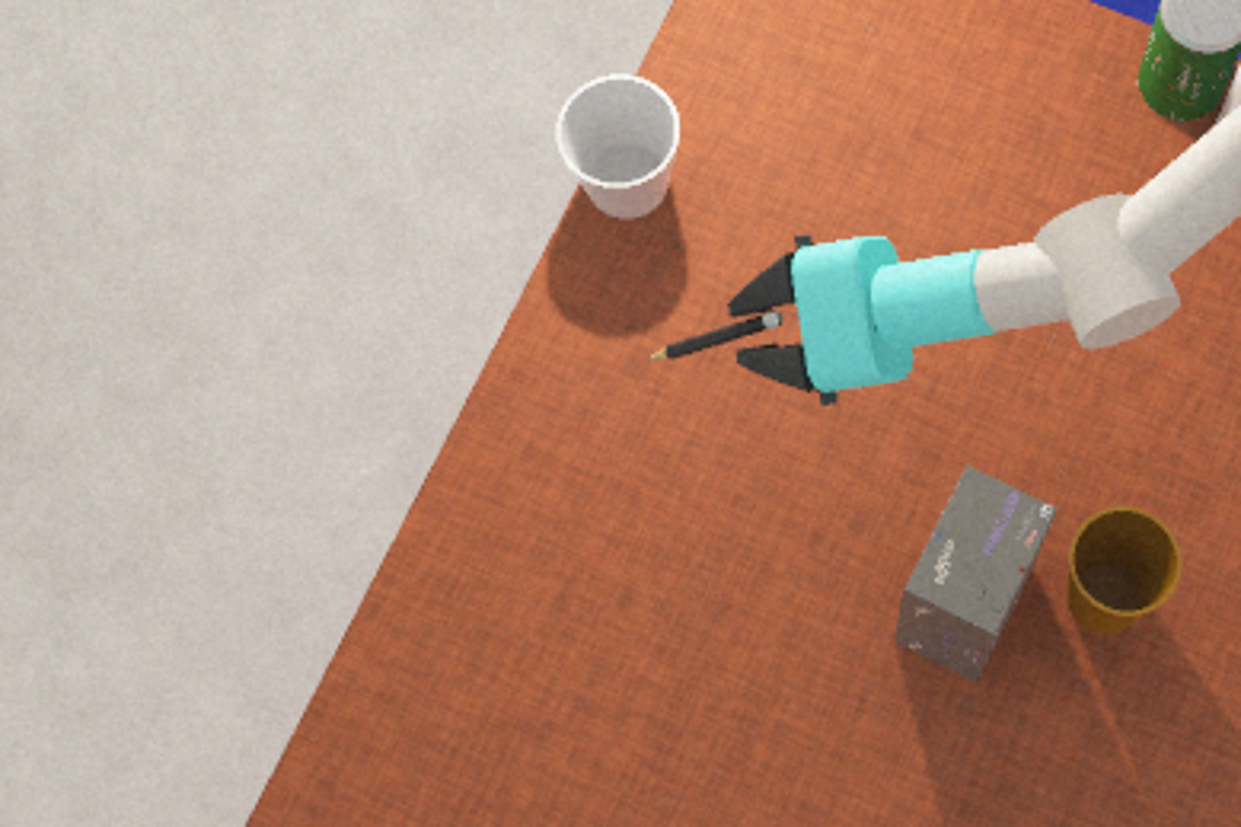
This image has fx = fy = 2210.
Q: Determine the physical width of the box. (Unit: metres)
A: 0.07 m
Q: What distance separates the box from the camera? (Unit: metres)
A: 1.4 m
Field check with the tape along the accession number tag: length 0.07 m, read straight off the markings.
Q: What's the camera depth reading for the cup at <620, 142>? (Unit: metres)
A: 1.66 m
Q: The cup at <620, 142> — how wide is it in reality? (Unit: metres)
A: 0.09 m
